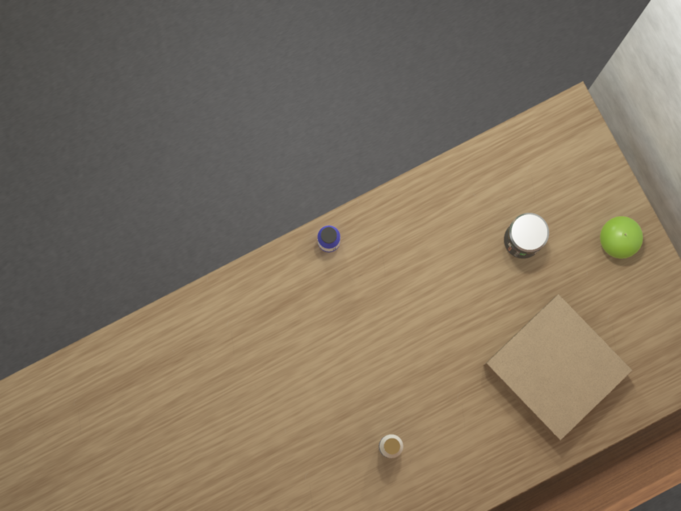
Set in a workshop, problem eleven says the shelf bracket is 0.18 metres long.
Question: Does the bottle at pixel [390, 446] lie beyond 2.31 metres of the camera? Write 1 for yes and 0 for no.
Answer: 1

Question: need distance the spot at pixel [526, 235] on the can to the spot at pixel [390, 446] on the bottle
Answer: 0.47 metres

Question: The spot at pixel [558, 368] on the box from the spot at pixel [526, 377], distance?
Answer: 0.06 metres

